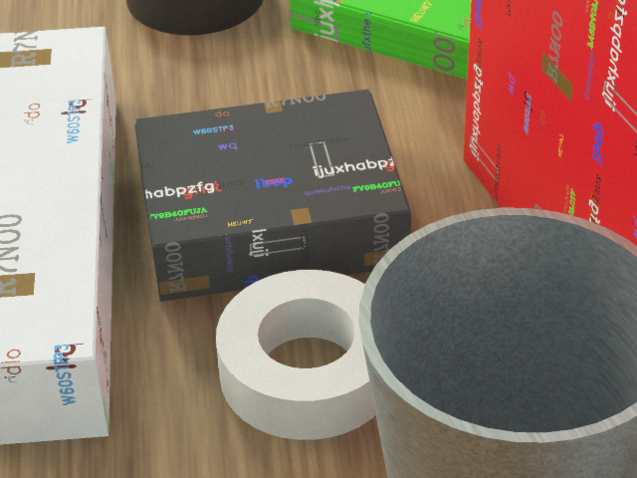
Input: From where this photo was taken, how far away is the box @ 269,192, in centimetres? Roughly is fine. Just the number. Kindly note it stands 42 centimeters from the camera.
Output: 42
